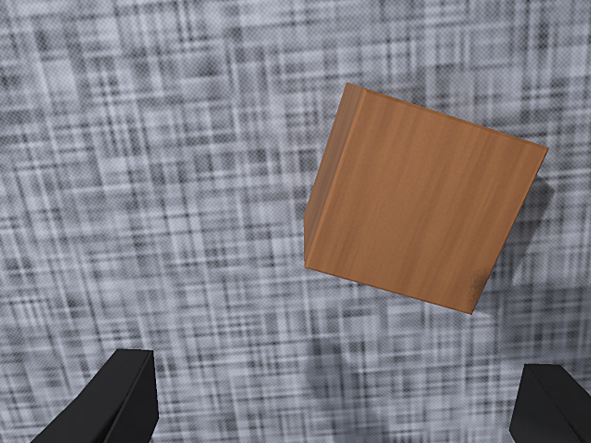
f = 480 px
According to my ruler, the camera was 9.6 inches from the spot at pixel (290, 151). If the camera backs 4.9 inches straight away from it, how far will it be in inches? 14.5
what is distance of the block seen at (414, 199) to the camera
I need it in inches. 7
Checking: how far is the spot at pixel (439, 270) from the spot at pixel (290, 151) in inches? 3.9
